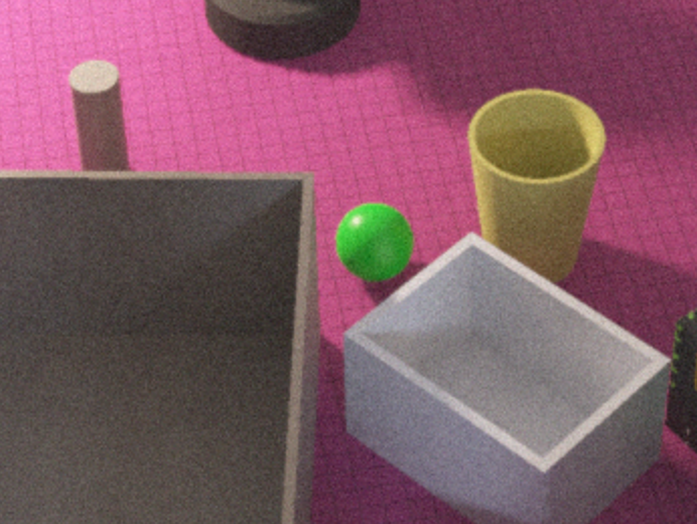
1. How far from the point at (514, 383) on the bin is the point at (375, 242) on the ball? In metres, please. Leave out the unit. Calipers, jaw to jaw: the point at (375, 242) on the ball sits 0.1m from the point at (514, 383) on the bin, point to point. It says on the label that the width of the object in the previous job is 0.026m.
0.1
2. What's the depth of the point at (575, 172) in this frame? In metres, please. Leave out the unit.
1.2
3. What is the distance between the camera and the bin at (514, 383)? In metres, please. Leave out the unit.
1.2
